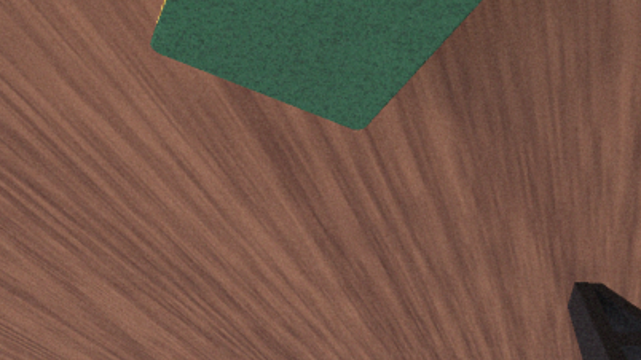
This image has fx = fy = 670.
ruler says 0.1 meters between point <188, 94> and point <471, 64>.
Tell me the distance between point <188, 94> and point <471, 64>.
0.1 meters
